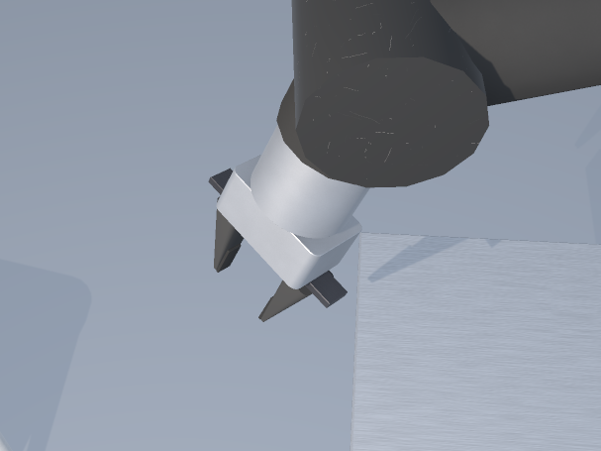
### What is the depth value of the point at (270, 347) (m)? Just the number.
1.646

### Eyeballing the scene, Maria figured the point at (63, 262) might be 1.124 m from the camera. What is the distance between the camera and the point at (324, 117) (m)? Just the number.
0.516

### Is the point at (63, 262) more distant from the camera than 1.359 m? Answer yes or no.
Yes.

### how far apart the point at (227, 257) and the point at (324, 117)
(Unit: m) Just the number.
0.228

